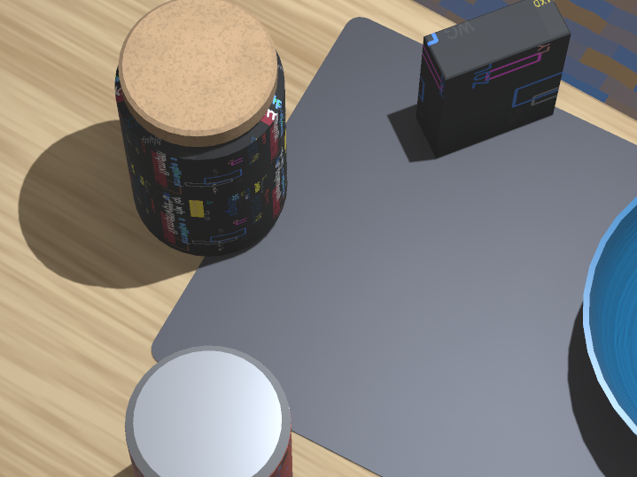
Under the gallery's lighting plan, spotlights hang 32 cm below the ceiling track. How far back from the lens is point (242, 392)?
approximately 98 cm
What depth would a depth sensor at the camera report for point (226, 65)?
approximately 101.2 cm
